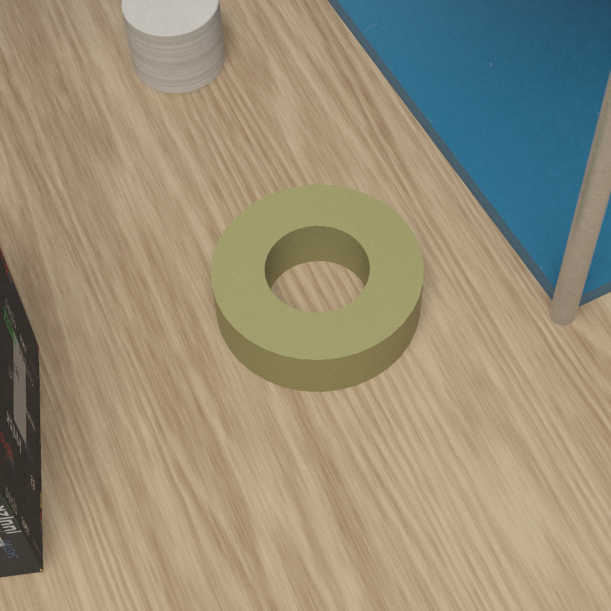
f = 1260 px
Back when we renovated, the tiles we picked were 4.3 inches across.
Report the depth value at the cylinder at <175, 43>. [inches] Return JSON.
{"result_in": 16.9}
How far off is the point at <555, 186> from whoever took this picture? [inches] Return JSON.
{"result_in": 16.3}
